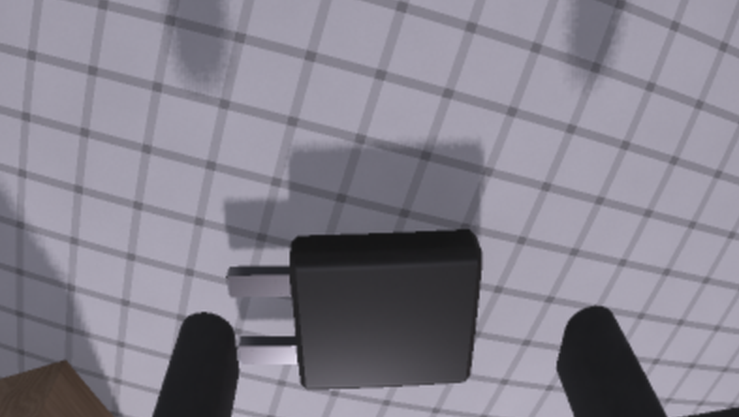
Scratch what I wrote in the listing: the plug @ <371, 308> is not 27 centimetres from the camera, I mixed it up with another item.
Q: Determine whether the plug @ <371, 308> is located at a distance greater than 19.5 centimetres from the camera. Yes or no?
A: no
